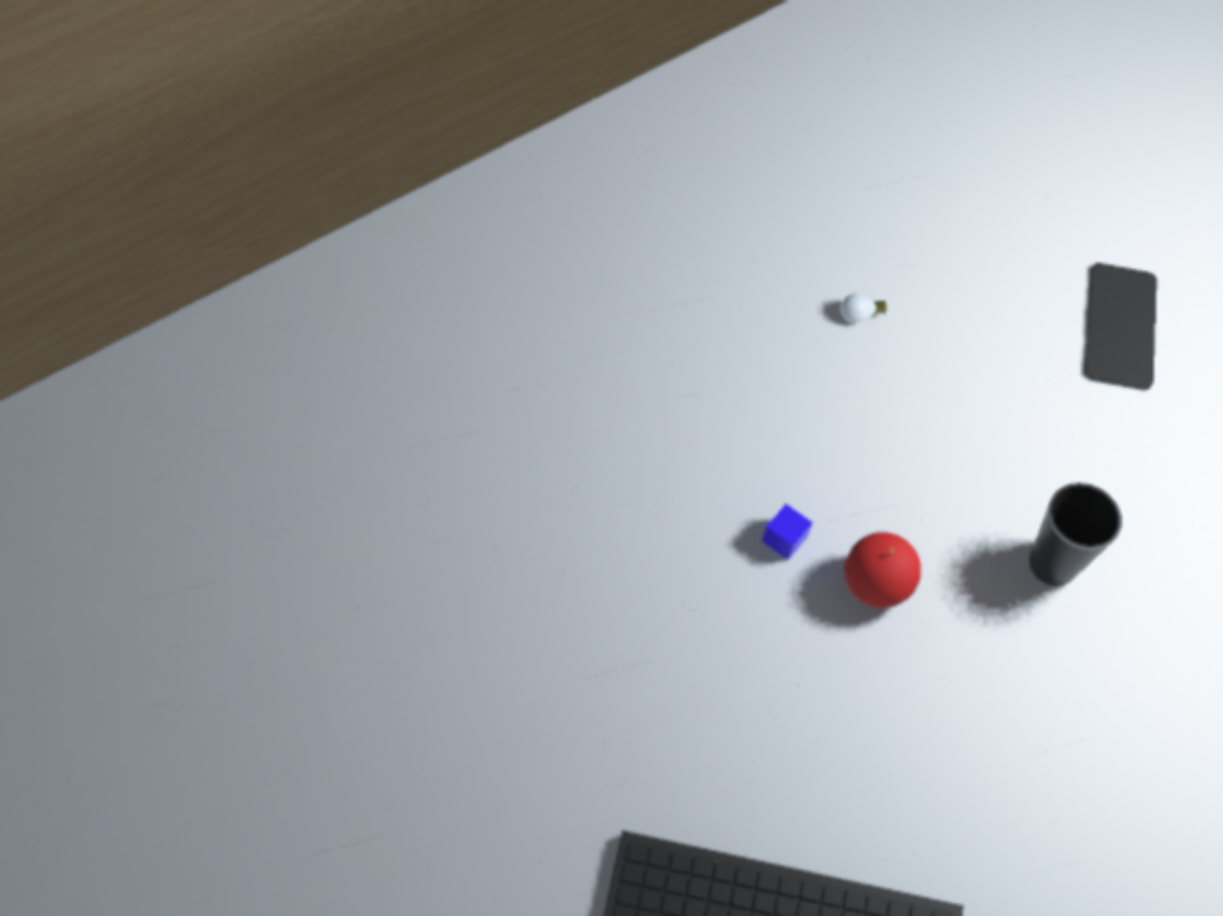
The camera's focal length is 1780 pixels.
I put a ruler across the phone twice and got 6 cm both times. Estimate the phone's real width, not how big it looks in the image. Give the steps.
True size = 6.0 cm (from the question)
No estimate is needed, so the answer is 6.0 cm.
